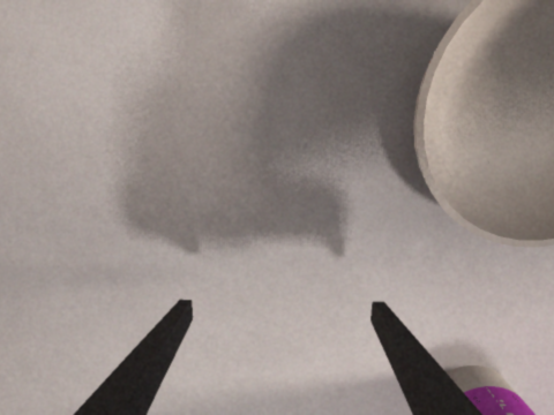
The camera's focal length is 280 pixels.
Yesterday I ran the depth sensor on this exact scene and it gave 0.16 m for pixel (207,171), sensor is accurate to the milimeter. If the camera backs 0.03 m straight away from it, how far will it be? 0.19 m.
